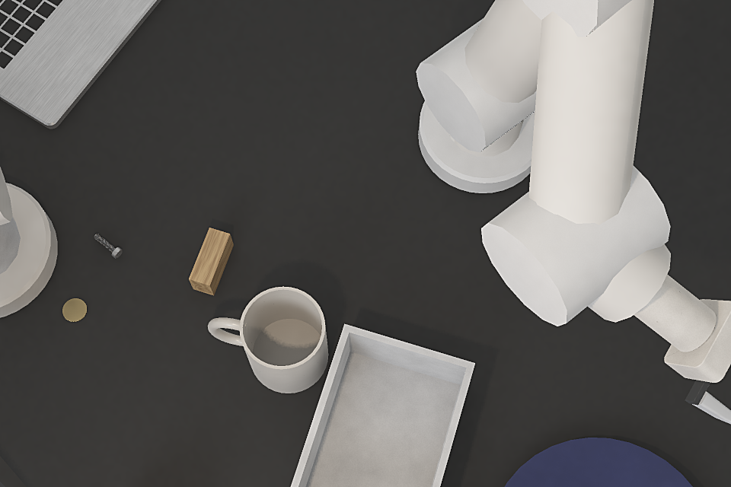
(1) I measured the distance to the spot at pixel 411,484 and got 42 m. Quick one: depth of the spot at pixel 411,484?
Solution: I think there's been a mix-up: it looks like 42.3 inches, not 42 m.
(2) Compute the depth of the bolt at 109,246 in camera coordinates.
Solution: 45.4 inches
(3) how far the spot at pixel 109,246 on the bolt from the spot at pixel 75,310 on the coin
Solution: 2.9 inches
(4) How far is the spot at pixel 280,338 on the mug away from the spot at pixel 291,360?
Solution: 1 inch
